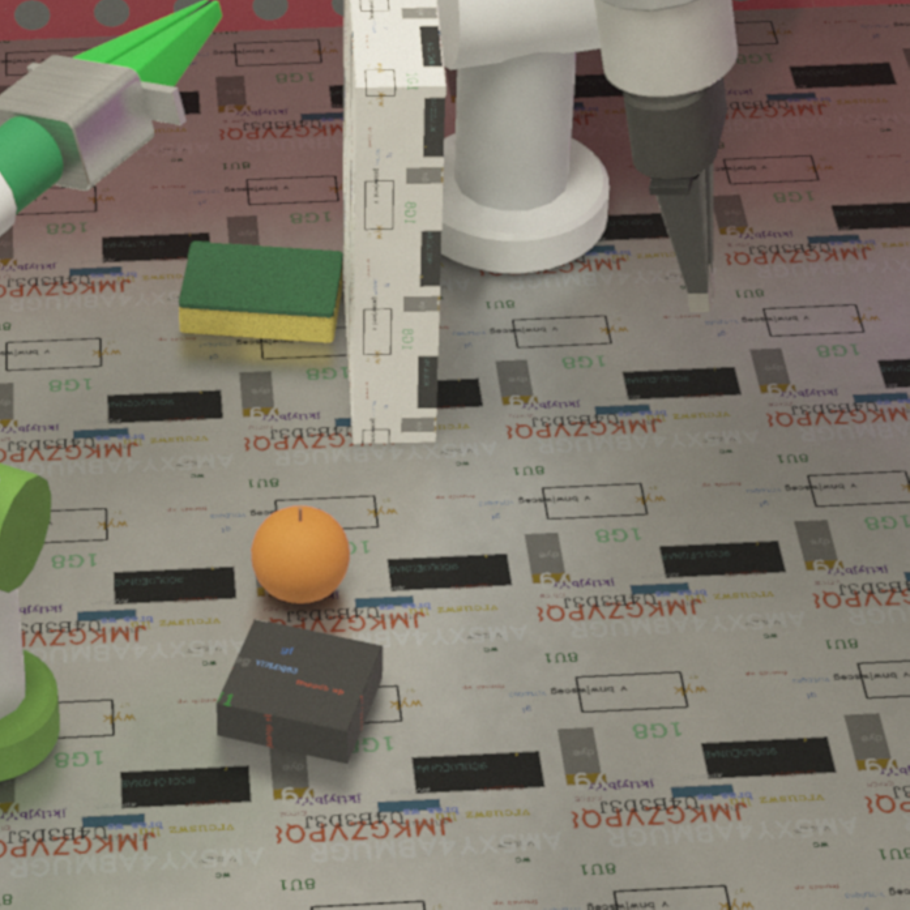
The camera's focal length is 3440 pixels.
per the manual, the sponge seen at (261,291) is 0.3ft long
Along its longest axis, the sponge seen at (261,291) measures 0.3ft.
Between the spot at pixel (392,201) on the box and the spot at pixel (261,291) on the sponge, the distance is 0.6ft.
